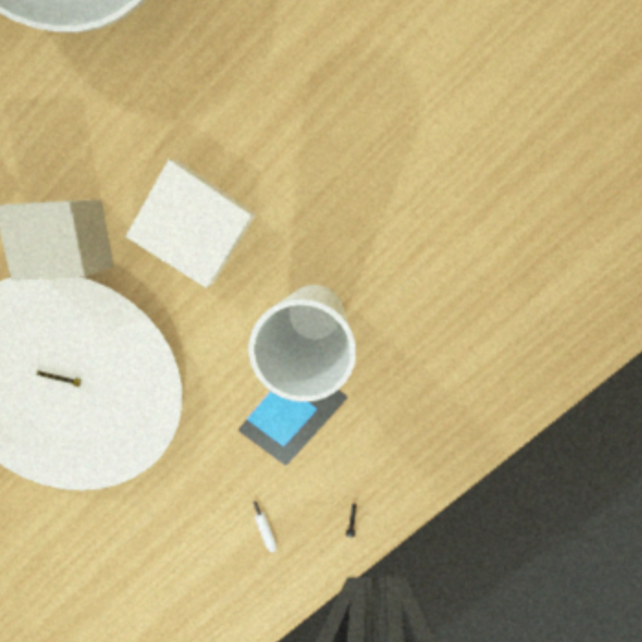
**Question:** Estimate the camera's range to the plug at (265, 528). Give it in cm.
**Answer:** ~51 centimeters

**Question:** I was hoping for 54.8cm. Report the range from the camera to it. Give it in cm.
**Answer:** ~51 centimeters

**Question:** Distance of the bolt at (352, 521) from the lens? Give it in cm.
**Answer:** ~50.5 centimeters

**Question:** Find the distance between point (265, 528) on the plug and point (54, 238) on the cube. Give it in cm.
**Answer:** ~29.2 centimeters

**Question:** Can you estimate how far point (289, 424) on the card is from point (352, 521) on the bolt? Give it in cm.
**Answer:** ~10.8 centimeters

